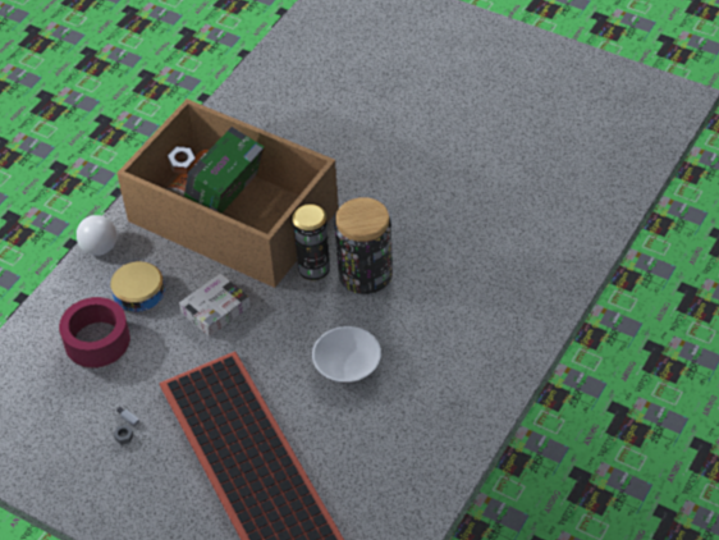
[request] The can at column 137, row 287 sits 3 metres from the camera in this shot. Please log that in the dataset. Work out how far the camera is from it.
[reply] 3 metres
